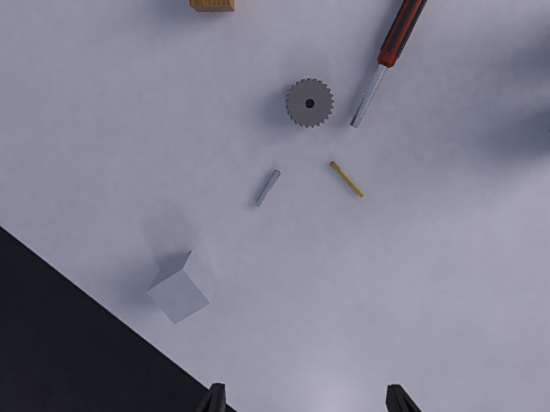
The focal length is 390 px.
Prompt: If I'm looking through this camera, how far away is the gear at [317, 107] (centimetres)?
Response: 32.7

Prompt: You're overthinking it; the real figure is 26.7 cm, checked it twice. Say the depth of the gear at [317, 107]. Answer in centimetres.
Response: 26.7

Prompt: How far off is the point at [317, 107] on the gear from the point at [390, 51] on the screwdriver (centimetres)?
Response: 6

